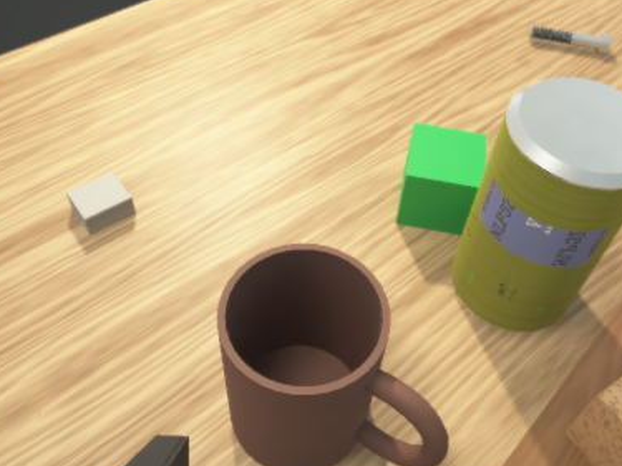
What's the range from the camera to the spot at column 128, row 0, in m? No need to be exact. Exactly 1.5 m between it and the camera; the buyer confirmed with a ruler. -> It's 1.5 m away.
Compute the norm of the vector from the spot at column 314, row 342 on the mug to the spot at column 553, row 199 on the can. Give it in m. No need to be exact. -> I get 0.1 m.
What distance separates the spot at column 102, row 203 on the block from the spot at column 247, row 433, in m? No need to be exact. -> 0.13 m
